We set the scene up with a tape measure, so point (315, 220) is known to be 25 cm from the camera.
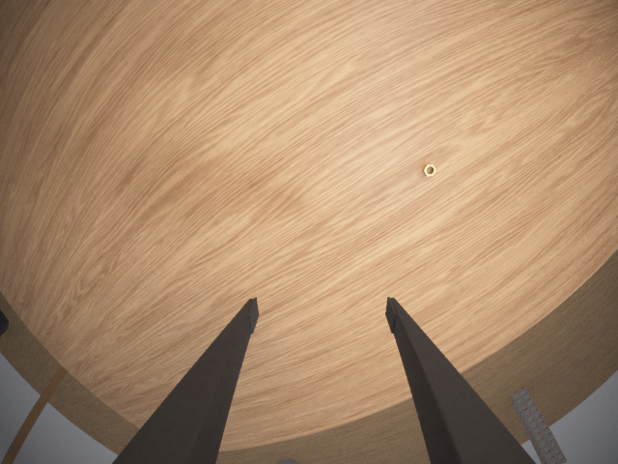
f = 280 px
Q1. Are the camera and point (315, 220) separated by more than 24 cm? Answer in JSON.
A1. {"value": true}

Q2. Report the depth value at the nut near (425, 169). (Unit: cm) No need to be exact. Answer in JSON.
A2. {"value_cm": 22}

